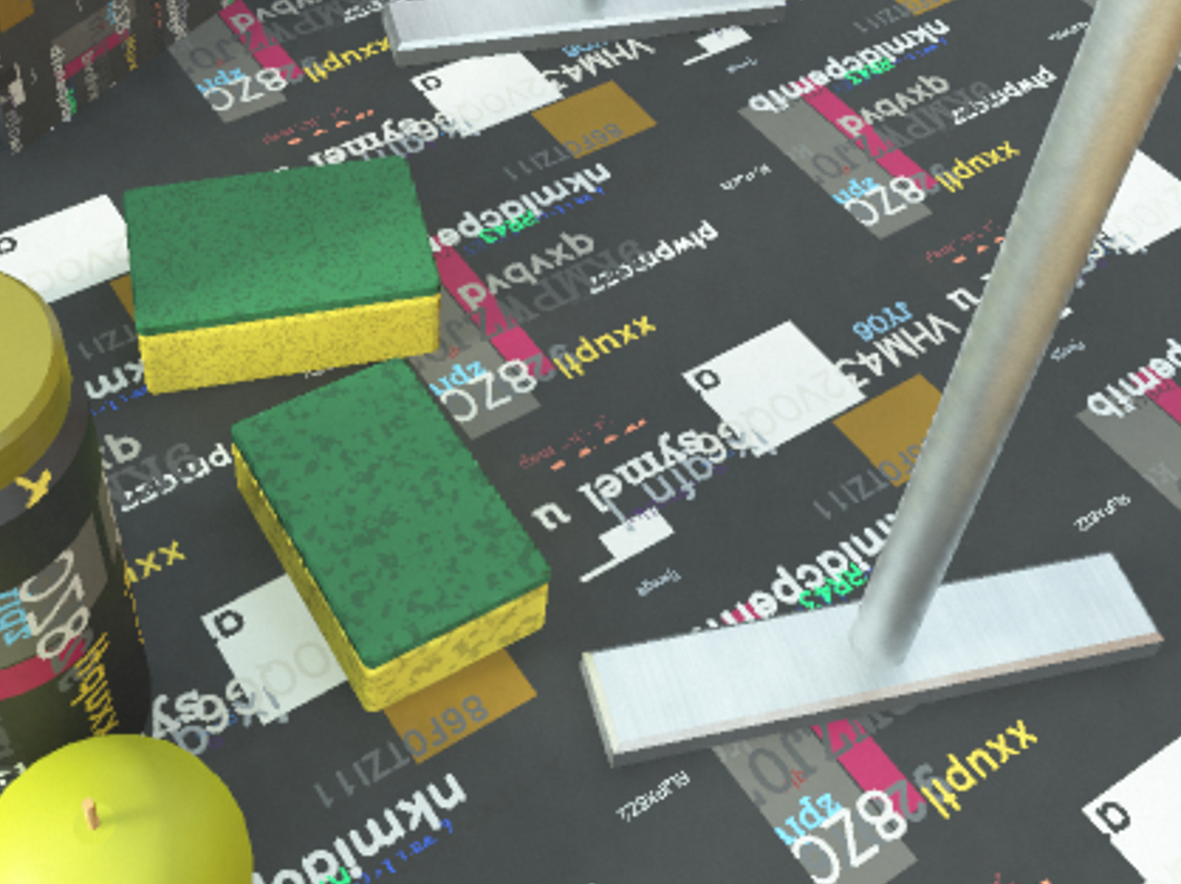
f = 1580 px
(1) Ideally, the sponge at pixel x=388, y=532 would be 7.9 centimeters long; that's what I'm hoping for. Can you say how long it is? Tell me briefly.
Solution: The longest visible dimension of the sponge at pixel x=388, y=532 is 9.1 centimeters.
